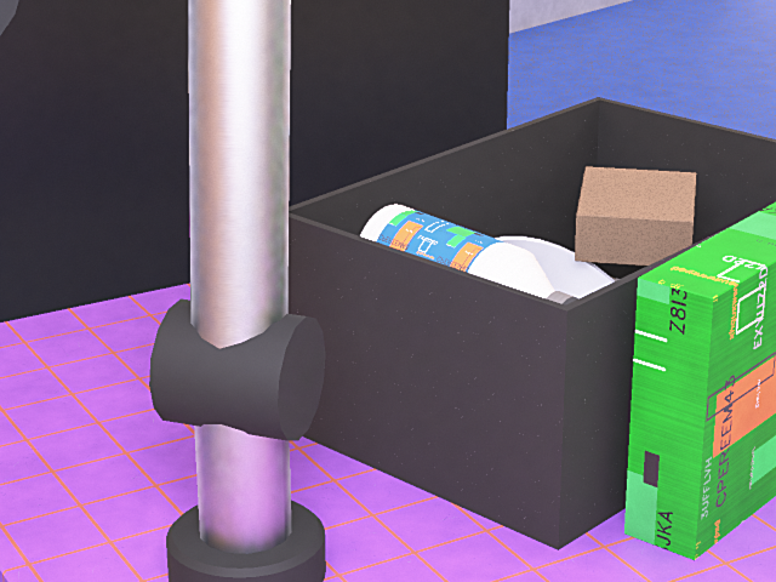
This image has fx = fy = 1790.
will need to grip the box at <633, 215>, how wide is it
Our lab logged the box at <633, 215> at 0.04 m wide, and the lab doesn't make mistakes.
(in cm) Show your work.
Real size ≈ 4.0 cm (as stated)
Answer: 4.0 cm
